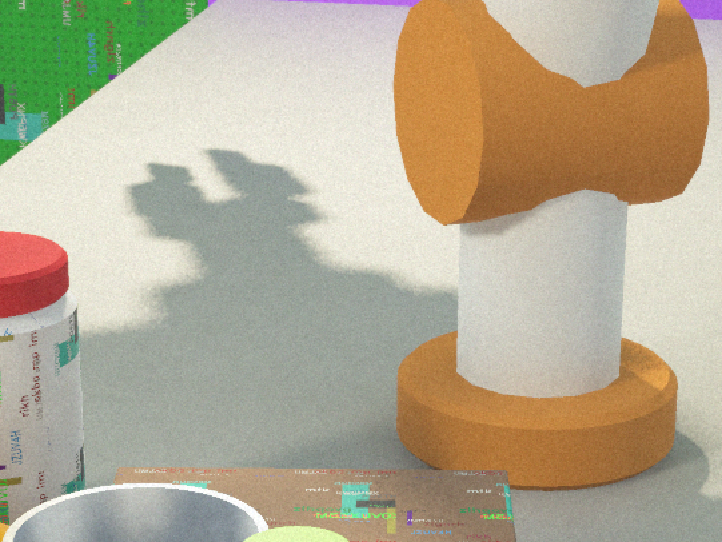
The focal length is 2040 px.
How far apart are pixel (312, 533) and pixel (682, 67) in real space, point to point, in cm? It's about 39.5cm.
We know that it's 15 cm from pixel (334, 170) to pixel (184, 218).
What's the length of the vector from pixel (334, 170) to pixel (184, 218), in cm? 15cm
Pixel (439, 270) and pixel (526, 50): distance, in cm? I get 35.8cm.
